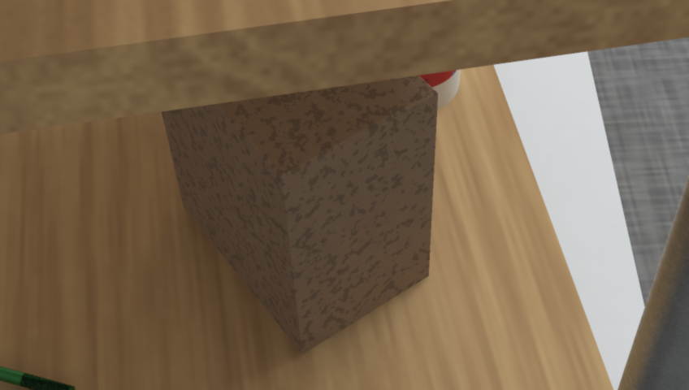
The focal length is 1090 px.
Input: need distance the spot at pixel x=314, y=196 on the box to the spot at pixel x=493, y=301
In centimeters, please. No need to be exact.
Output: 10 centimetres
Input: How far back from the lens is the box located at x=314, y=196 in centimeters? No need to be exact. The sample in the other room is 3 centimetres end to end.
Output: 33 centimetres
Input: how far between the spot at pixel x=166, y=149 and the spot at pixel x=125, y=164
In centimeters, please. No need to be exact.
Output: 2 centimetres
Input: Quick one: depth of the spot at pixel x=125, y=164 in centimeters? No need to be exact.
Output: 45 centimetres
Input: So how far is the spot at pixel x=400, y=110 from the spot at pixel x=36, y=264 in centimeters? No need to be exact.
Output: 17 centimetres
